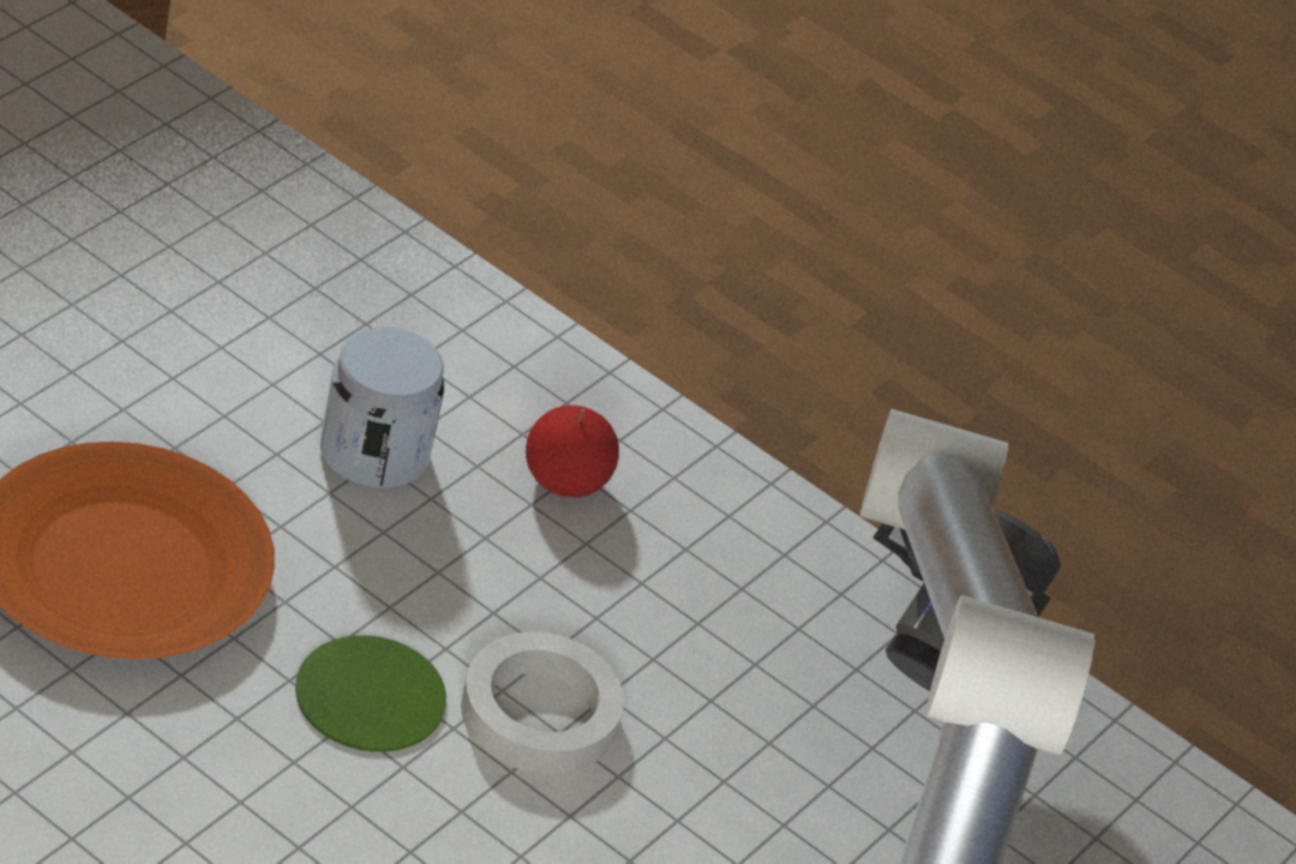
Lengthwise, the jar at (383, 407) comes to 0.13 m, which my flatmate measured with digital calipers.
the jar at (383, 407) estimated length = 0.13 m
